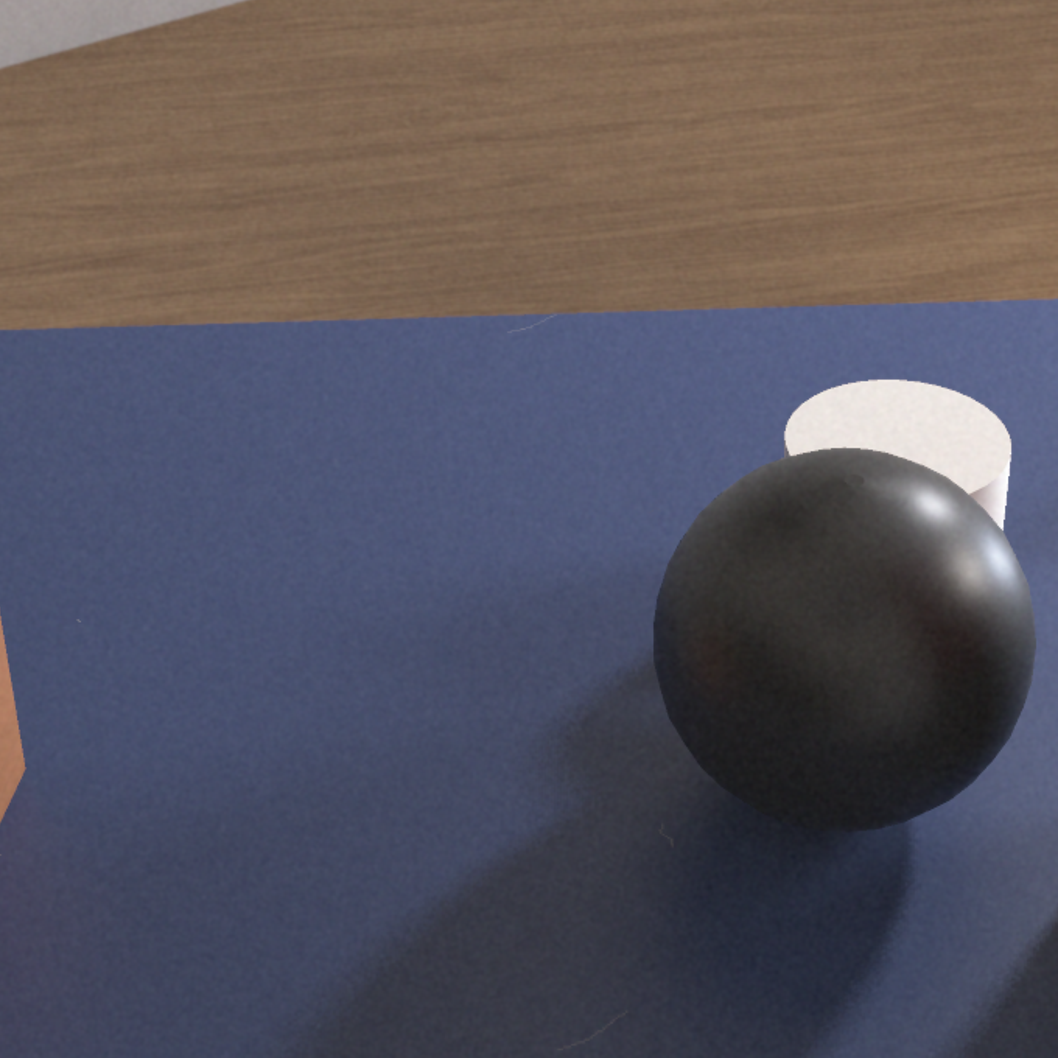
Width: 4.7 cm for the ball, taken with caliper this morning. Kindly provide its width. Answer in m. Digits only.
0.047
